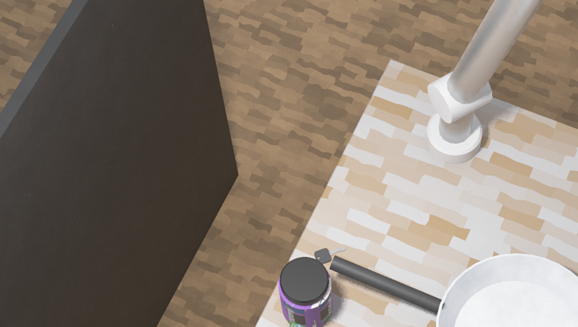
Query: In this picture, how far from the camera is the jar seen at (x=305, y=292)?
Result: 1.78 m
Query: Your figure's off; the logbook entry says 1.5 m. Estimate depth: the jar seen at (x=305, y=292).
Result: 1.5 m
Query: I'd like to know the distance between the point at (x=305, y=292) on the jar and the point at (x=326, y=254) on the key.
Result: 0.13 m
